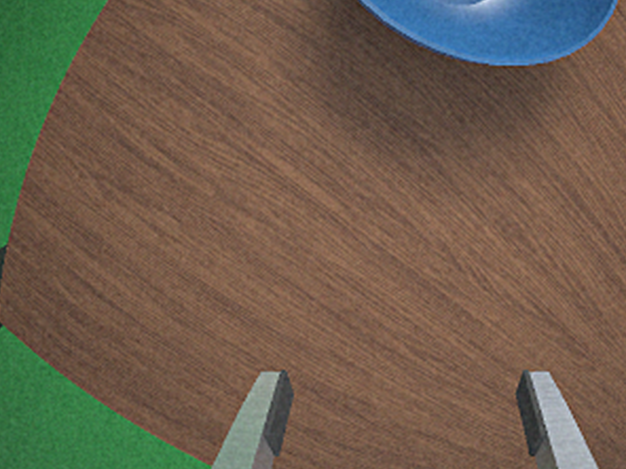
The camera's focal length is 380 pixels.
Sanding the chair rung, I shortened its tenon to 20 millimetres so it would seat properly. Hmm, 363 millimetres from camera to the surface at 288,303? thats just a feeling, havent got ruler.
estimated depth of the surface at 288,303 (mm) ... 302
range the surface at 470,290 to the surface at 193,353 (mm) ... 249
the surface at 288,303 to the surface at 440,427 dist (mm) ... 207
